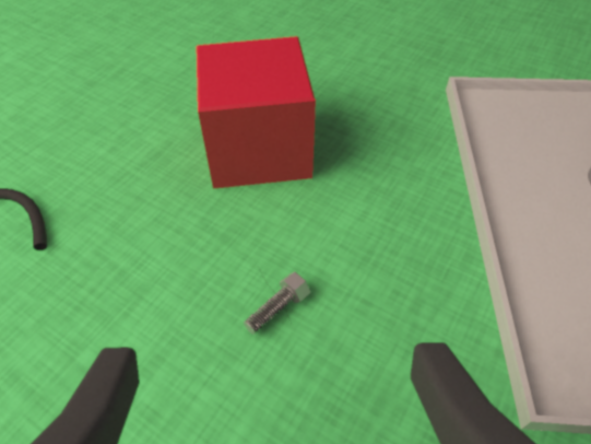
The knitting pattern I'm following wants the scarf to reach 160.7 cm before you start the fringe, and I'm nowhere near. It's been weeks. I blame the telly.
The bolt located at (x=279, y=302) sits 22.1 cm from the camera.
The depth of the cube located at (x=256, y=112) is 23.7 cm.
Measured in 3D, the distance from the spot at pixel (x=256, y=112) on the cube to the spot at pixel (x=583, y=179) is 18.9 cm.
